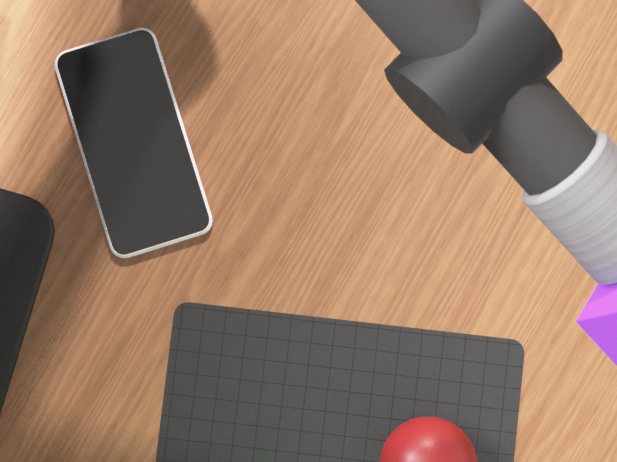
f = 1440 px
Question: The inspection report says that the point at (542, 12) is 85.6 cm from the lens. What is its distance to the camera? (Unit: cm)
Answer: 85.6 cm

